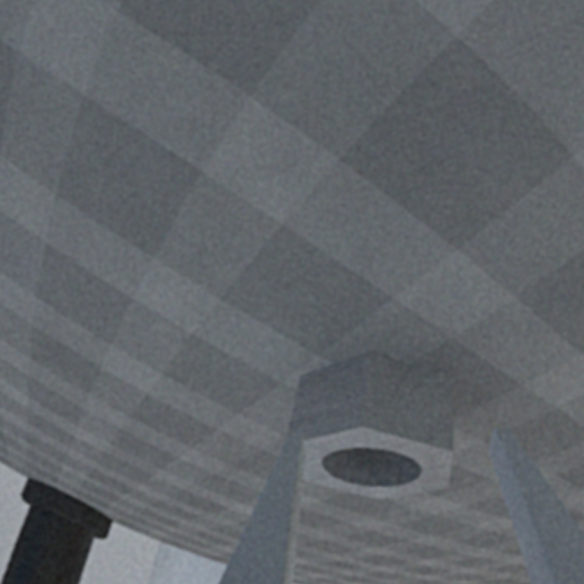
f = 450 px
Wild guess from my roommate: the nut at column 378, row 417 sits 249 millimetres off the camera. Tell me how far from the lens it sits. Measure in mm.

89 millimetres.

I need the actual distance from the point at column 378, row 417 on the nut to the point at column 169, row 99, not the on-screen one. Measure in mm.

73 millimetres.

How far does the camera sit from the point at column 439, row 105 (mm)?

59 millimetres.

